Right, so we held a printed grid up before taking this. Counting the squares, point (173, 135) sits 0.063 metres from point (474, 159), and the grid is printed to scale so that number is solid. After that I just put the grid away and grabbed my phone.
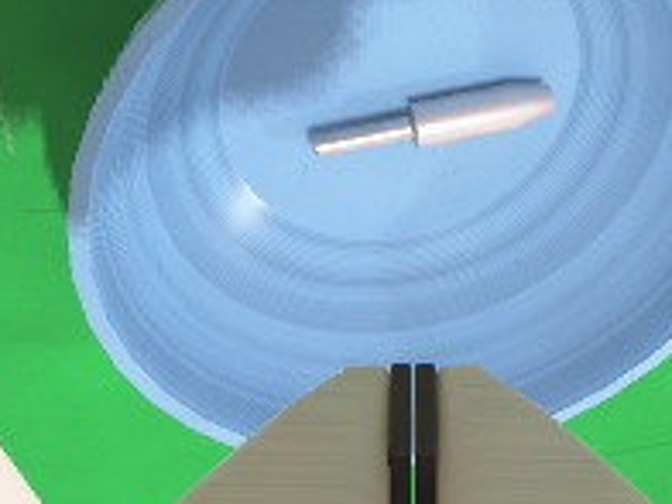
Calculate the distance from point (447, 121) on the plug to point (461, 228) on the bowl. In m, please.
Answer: 0.034 meters
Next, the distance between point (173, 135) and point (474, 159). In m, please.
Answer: 0.063 meters
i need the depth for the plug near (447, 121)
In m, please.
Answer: 0.286 meters
